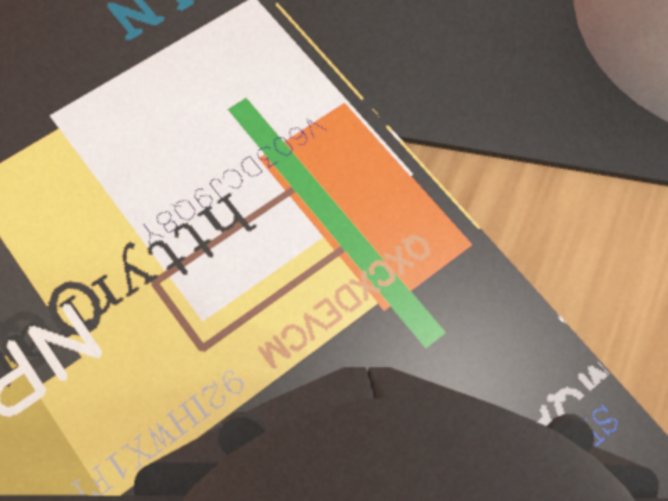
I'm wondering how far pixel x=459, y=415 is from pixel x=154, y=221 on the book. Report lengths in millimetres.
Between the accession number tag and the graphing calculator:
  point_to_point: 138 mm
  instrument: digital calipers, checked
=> 95
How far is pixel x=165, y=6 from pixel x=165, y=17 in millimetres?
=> 3
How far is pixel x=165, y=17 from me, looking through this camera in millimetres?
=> 167
